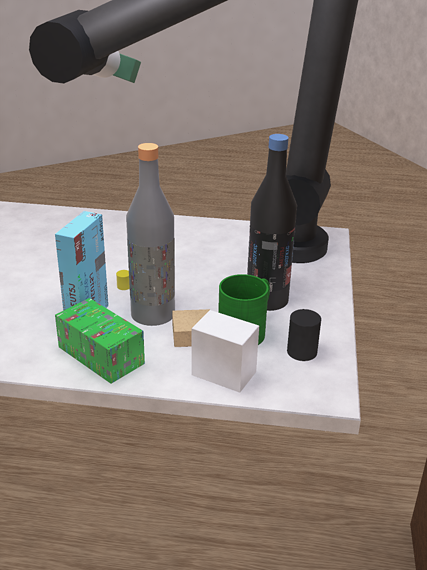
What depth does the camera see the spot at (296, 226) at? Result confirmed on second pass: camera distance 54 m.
That 54 m doesn't fit this picture. I'd estimate 54 inches.
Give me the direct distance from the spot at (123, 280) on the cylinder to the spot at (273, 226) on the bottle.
12 inches
